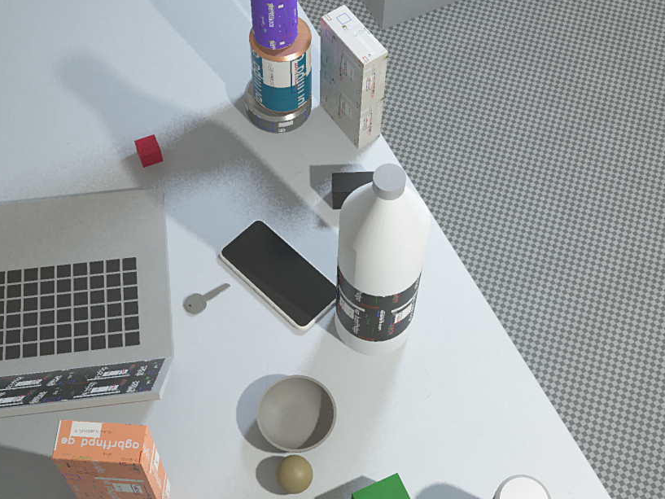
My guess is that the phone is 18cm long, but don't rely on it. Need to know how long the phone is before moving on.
roughly 14.3cm
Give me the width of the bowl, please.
roughly 8.6cm
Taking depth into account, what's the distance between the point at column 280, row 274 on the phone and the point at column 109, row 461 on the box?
roughly 36.2cm
